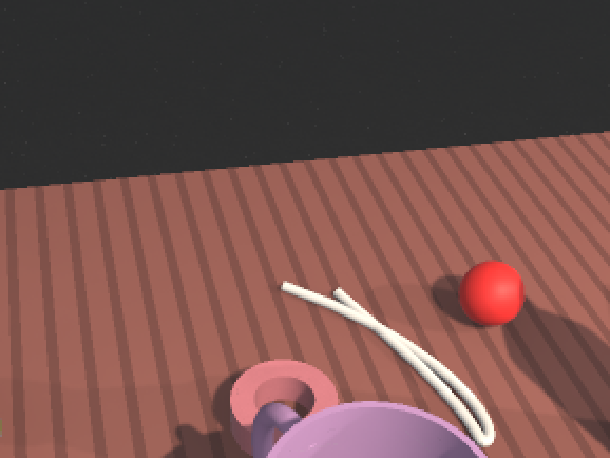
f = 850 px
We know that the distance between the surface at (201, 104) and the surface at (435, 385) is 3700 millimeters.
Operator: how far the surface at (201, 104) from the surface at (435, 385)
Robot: 3700 millimeters.
